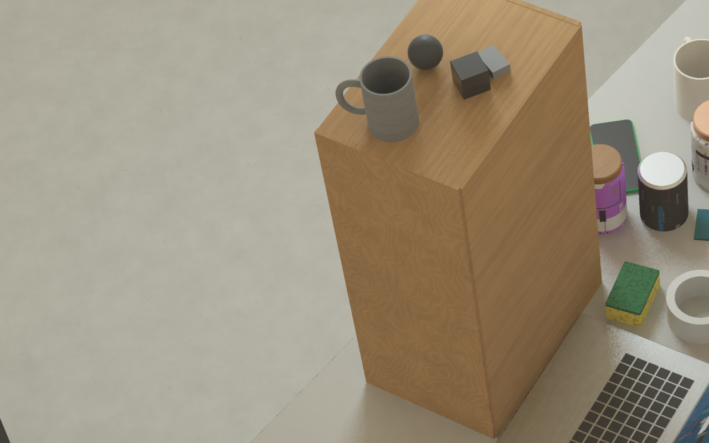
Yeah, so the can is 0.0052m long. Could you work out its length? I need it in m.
That 0.0052m doesn't fit this picture. I'd estimate 0.13m.
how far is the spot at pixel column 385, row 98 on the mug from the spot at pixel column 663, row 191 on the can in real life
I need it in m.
About 0.71m
